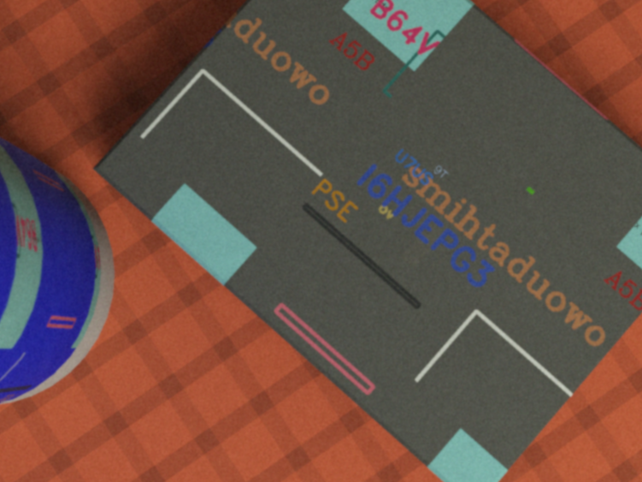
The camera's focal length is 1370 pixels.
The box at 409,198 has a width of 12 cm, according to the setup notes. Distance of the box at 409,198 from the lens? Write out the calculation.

Actual span ≈ 12.0 cm (from the question)
Edges: (221, 28), (598, 363)
Span in the image = √((598 - 221)² + (363 - 28)²) = 504 px
Distance from the camera = focal length · actual span / span in the image = 1370 · 12.0 / 504 = 32.6 cm
